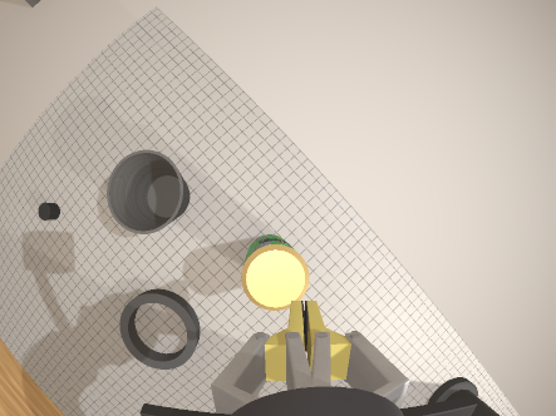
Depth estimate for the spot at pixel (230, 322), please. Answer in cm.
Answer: Around 36.3 cm
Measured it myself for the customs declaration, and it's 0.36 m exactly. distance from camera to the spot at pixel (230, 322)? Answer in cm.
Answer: 36 cm
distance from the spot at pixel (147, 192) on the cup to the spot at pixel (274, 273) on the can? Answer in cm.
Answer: Around 20.6 cm
